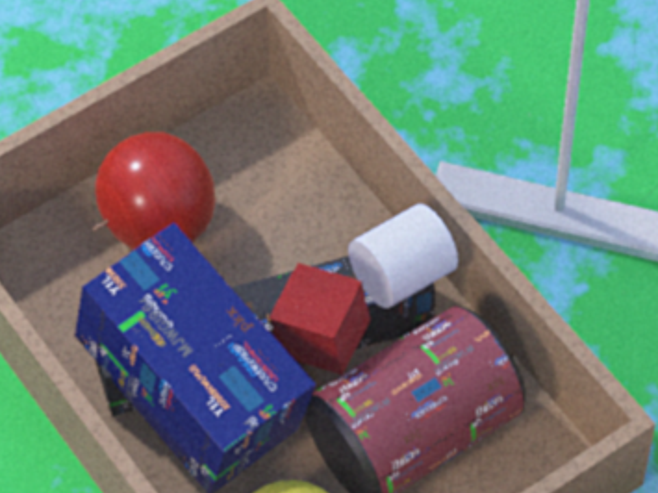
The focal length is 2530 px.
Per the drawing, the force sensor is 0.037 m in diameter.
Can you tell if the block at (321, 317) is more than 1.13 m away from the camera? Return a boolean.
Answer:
true
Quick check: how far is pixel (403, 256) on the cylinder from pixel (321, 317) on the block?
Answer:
approx 0.06 m
